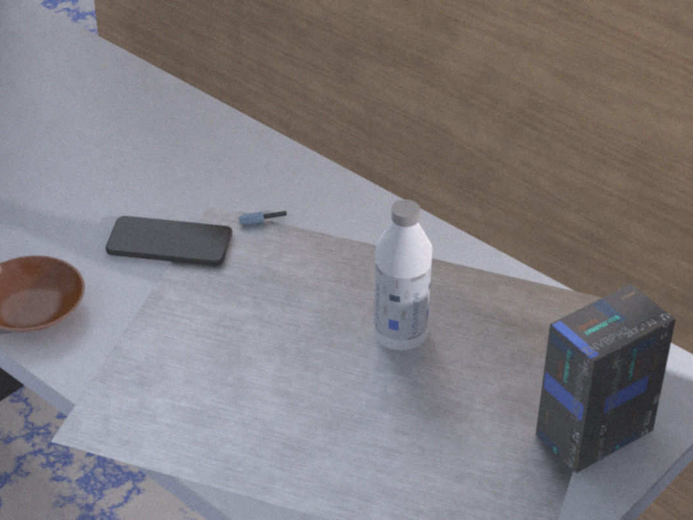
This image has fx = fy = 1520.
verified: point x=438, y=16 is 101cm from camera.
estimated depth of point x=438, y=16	101cm.
